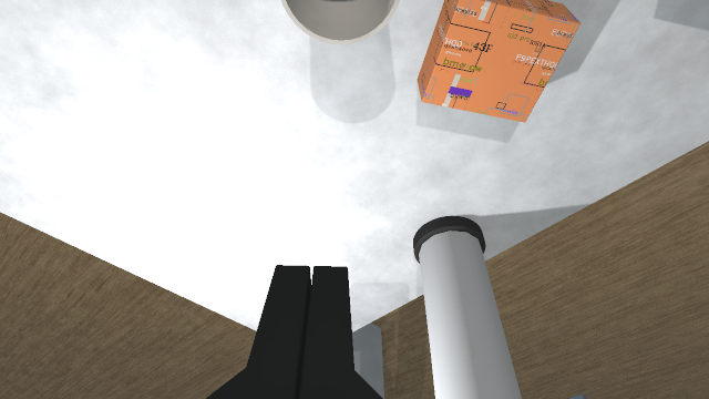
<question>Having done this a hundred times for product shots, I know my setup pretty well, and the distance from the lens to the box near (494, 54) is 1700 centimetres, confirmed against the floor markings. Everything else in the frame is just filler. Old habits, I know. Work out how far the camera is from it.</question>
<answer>About 37 centimetres, going by the photo. Is 1700 centimetres a typo?</answer>
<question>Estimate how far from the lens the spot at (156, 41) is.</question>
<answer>40.6 centimetres</answer>
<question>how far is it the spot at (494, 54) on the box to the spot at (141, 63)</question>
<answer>31.7 centimetres</answer>
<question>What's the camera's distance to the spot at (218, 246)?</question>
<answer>59.5 centimetres</answer>
